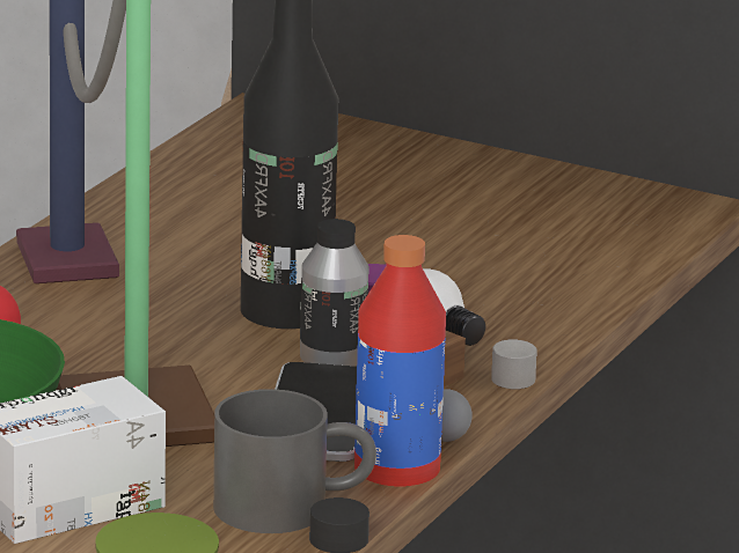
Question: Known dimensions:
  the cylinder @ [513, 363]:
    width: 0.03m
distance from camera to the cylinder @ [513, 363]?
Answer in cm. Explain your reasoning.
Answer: Physical size ≈ 3.0 cm (from the question)
Edge pixels: (492, 364), (535, 364)
Apparent size = 535 - 492 = 43 px
Focal length ≈ 3830 px
Depth = focal length × physical size / apparent size = 3830 × 3.0 / 43 = 267.2 cm
